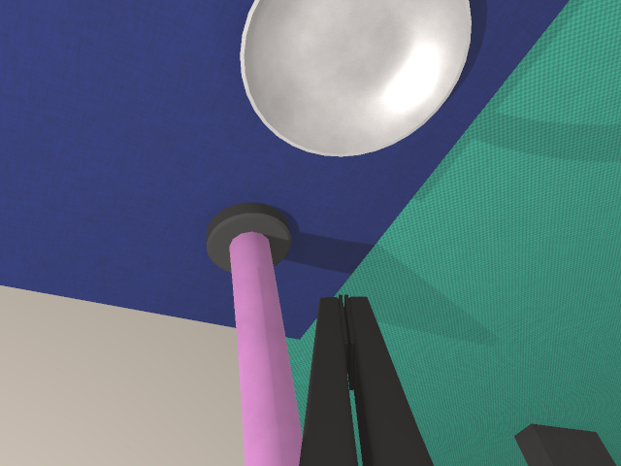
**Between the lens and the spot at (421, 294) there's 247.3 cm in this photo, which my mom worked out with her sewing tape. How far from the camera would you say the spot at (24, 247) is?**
67.9 cm

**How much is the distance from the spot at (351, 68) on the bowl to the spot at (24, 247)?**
47.3 cm

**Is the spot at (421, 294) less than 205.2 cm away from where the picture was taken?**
no

